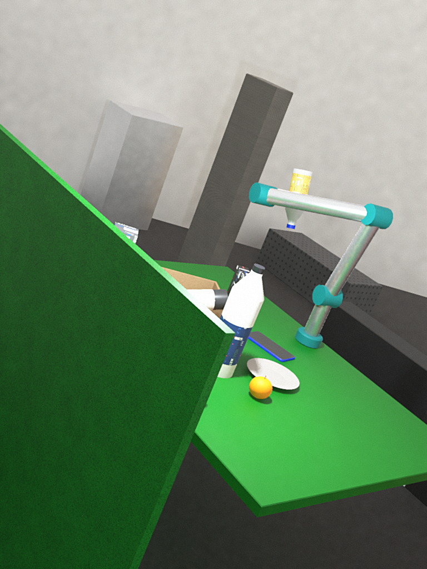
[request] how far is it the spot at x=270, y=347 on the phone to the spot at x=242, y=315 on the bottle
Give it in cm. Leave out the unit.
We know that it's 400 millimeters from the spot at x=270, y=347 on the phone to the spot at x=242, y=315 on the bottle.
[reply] 40
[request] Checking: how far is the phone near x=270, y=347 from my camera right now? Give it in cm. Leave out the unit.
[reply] 233
